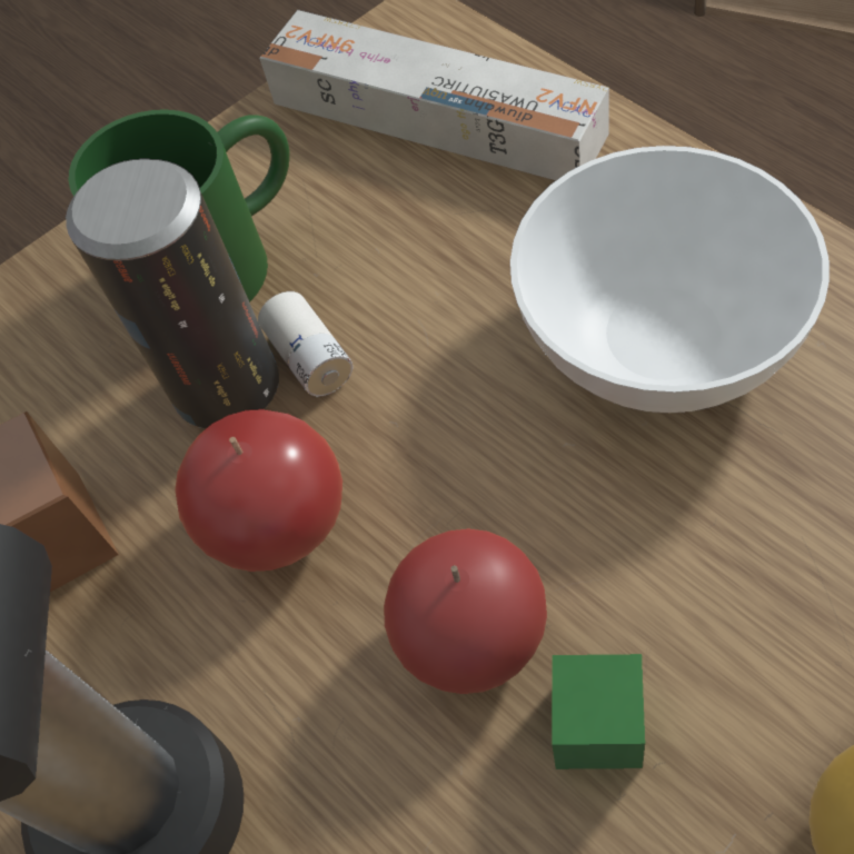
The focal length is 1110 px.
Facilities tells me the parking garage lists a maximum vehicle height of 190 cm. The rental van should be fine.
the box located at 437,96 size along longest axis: 20 cm
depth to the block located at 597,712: 42 cm
